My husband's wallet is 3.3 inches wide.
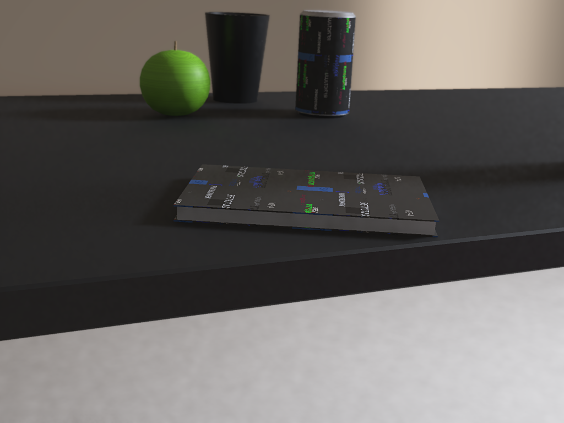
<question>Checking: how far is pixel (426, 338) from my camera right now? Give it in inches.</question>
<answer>About 95 inches from the camera.</answer>
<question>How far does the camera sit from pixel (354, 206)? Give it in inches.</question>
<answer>Somewhere near 20.7 inches.</answer>
